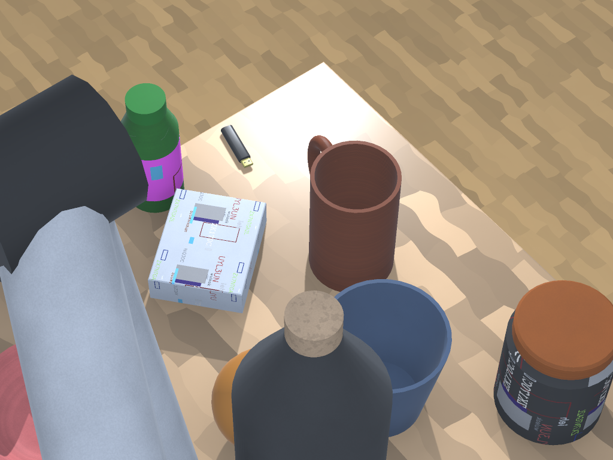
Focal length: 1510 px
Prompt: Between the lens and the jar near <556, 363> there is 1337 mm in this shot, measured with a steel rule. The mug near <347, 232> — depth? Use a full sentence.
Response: The distance from the camera to the mug near <347, 232> is 1462 mm.

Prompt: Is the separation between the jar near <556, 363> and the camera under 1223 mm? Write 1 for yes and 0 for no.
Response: 0

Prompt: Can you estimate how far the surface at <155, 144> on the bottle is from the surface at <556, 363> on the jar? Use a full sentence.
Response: In the real scene, the surface at <556, 363> on the jar and the surface at <155, 144> on the bottle are separated by 461 mm, point to point.

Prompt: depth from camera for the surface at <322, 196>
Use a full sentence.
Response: Seen from the camera, the surface at <322, 196> lies at a depth of 1446 mm.

